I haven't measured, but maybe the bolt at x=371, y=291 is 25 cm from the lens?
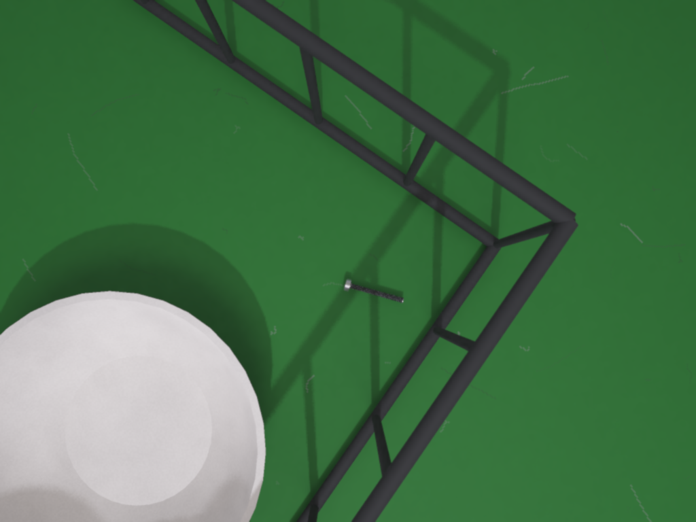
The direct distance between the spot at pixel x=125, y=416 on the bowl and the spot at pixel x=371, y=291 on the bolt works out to 12 cm.
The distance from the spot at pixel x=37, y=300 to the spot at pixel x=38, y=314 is 4 cm.
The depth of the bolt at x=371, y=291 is 24 cm.
